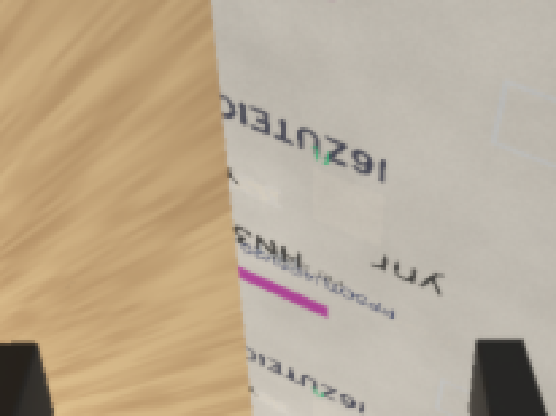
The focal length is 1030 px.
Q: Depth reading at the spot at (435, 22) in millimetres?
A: 151 mm
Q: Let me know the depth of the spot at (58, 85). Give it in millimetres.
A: 222 mm
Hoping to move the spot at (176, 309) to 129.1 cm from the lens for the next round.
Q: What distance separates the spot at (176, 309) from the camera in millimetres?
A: 279 mm
